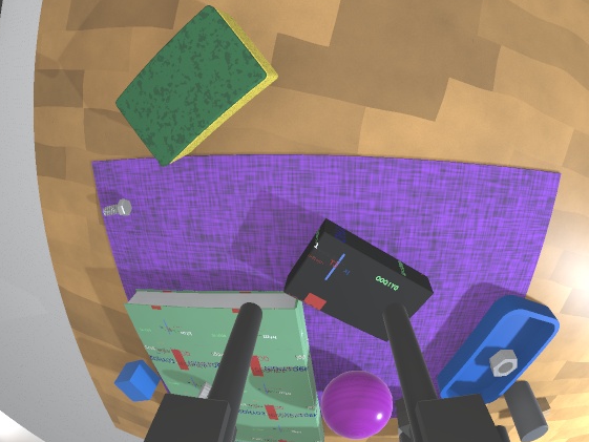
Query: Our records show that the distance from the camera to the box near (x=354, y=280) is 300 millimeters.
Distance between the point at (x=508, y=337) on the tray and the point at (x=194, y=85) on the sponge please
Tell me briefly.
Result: 444 millimeters
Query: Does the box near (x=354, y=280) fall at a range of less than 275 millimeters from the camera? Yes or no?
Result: No.
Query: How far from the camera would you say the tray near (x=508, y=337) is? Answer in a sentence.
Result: That's 340 millimeters.
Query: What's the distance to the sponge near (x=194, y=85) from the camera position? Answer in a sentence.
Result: That's 230 millimeters.
